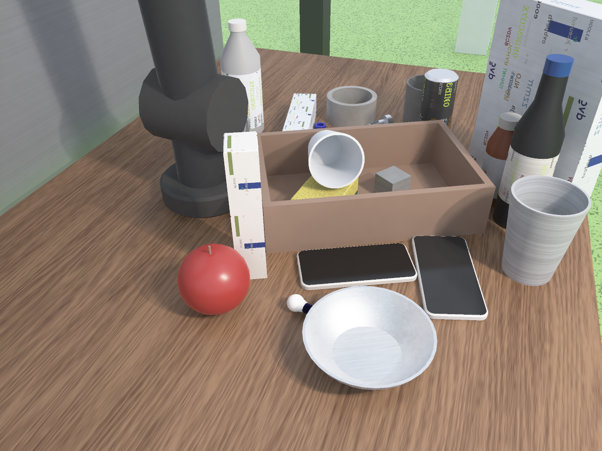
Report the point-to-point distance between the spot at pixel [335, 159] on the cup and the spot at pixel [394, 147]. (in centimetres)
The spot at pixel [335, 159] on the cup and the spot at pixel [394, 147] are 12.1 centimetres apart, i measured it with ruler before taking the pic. 12.1
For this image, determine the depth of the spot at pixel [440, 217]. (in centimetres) 78.7
